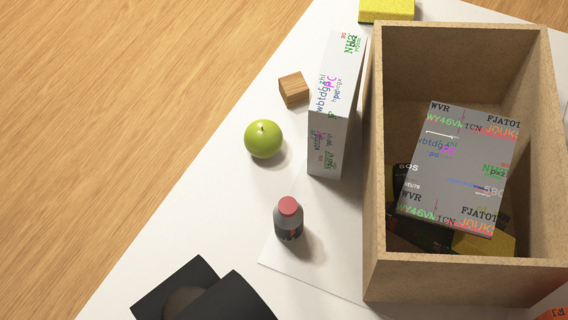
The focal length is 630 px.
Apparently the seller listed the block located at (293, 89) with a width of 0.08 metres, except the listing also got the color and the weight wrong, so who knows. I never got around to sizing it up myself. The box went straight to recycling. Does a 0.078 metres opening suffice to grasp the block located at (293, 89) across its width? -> yes
